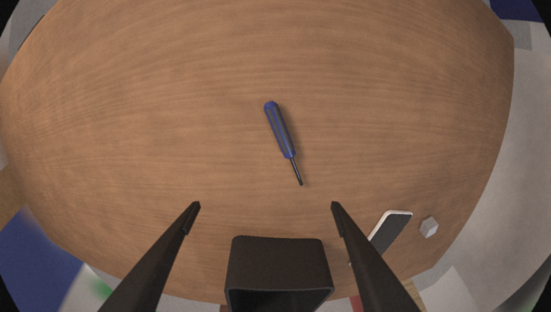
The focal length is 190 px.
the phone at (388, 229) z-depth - 267 mm.
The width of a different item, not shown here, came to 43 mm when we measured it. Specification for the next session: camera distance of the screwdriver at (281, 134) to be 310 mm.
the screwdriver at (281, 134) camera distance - 181 mm.
